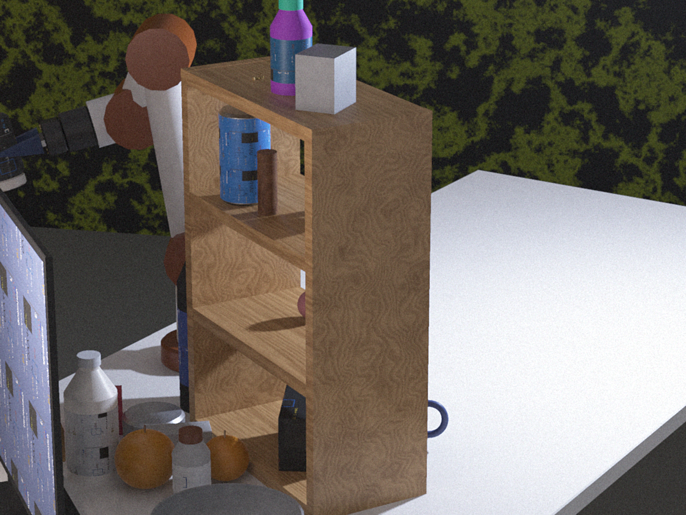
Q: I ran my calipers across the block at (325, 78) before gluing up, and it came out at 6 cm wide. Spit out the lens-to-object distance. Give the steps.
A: Physical size = 6.0 cm (as stated)
Opposite edges: (295, 78), (355, 78)
Apparent size = 355 − 295 = 60 px
Focal length ≈ 2050 px
Distance = focal length × physical size / apparent size = 2050 × 6.0 / 60 = 205.0 cm
